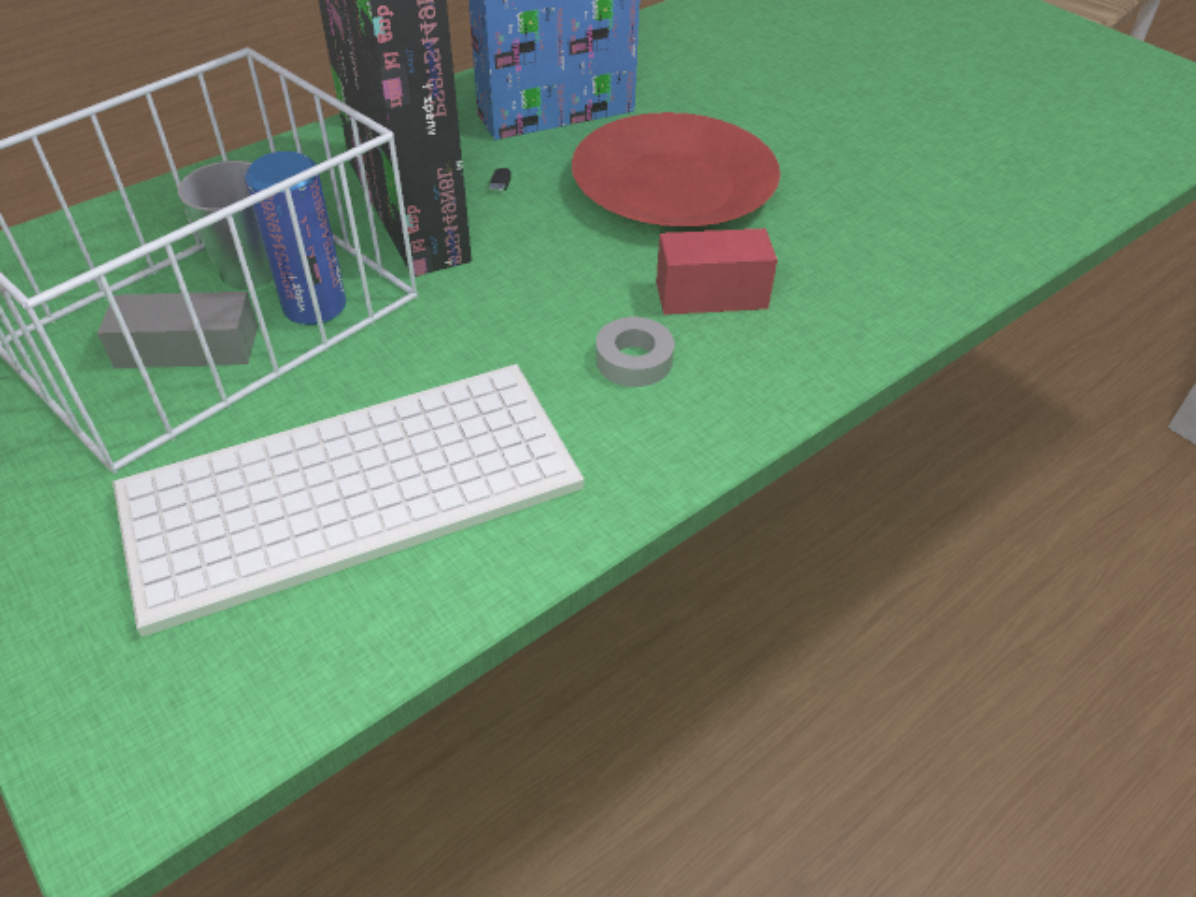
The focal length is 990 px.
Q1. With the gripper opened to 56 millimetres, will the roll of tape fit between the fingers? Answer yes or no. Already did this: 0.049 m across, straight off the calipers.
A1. Yes.

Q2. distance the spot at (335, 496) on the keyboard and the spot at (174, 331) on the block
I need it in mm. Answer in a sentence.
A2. The distance from the spot at (335, 496) on the keyboard to the spot at (174, 331) on the block is 169 millimetres.

